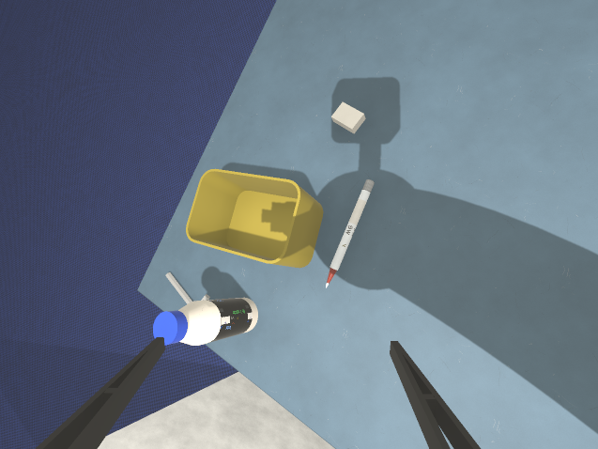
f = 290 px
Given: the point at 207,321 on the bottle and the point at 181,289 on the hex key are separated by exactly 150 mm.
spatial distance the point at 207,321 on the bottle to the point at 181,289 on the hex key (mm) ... 150
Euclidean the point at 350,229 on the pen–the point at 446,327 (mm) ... 136
